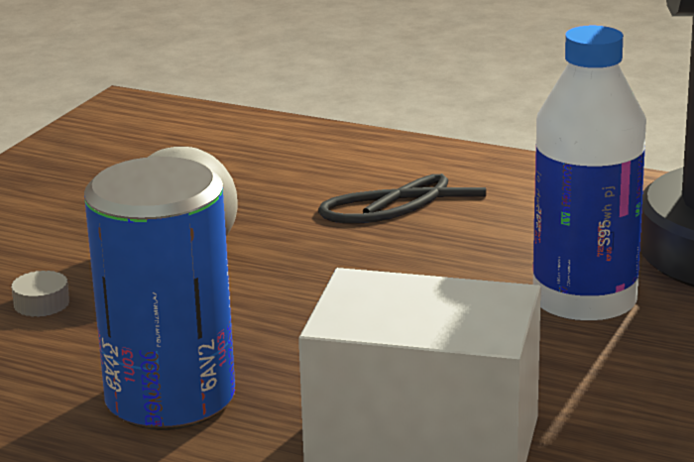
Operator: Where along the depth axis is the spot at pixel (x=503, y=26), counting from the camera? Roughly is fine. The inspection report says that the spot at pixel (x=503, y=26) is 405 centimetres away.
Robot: 405 centimetres.
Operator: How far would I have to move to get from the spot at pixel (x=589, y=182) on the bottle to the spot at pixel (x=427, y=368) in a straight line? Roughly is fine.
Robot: 22 centimetres.
